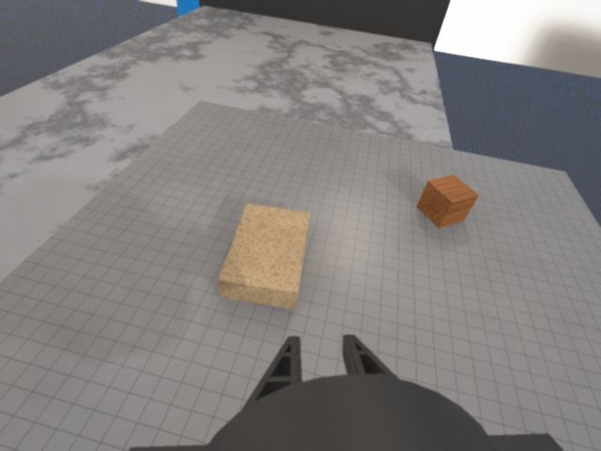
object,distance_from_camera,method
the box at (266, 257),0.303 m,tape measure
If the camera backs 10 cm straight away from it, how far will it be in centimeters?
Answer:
It works out to 40.3 cm.
